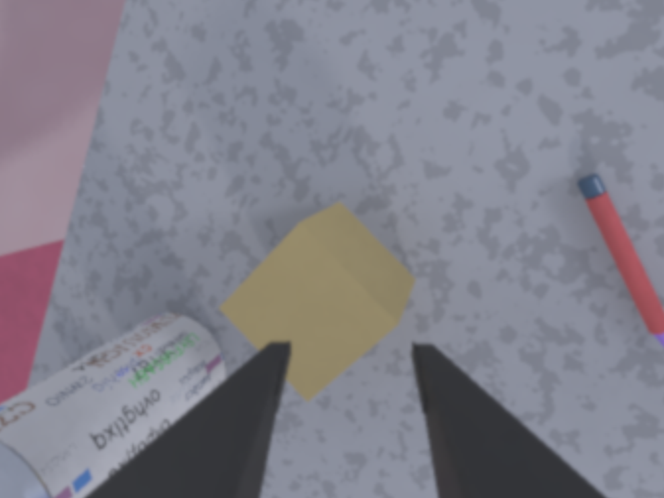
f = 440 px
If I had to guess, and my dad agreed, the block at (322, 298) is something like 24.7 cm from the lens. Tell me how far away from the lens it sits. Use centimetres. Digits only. 18.6
